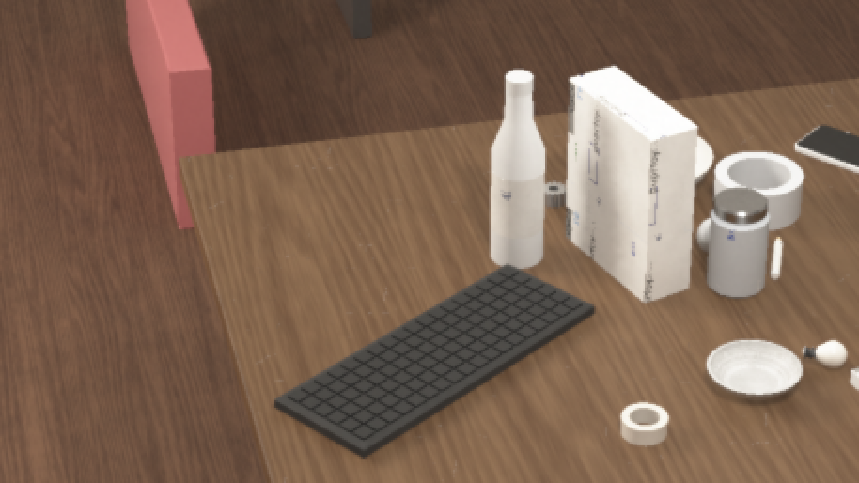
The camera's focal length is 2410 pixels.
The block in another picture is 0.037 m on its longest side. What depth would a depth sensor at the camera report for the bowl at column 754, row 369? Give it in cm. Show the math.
Physical size ≈ 9.7 cm
Endpoints: (709, 370), (801, 370)
Size in the image = 801 − 709 = 92 px
Depth = focal length × physical size / size in the image = 2410 × 9.7 / 92 = 254.1 cm
